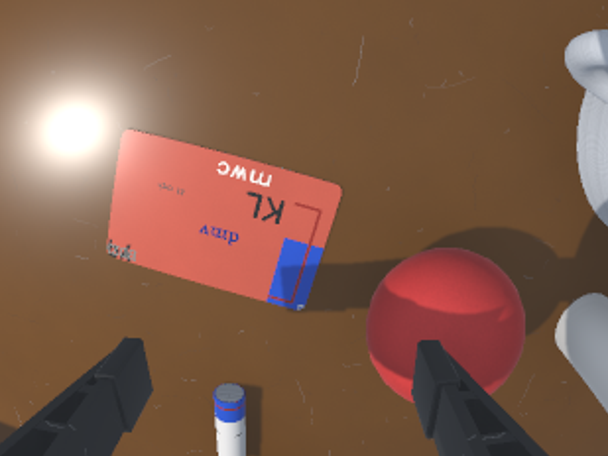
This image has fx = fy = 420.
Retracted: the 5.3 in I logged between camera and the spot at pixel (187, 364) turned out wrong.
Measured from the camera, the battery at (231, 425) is 6.9 in away.
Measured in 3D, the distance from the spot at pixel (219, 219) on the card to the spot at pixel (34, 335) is 4.8 in.
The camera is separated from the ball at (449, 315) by 4.5 in.
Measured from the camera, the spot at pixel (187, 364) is 7.2 in away.
